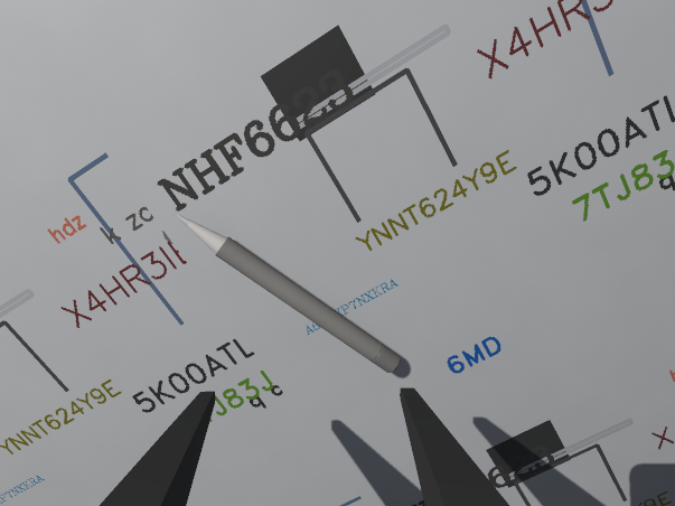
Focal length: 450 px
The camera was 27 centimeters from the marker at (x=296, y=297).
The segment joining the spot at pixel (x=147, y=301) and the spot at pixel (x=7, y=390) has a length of 12 centimeters.
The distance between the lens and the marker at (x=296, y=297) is 27 centimeters.
